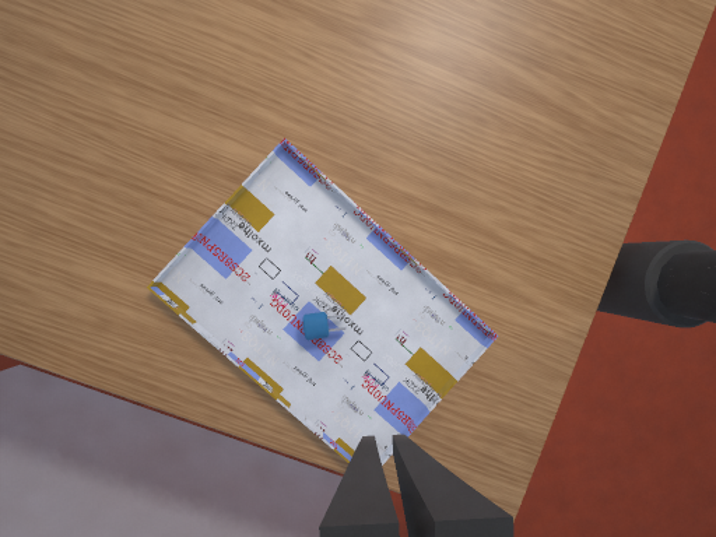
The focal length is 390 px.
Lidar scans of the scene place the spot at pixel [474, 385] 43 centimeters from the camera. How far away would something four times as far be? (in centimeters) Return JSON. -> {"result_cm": 172}
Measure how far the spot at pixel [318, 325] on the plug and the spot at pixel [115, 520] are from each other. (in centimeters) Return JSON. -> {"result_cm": 66.2}
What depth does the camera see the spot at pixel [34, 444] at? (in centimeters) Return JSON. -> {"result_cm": 82.3}
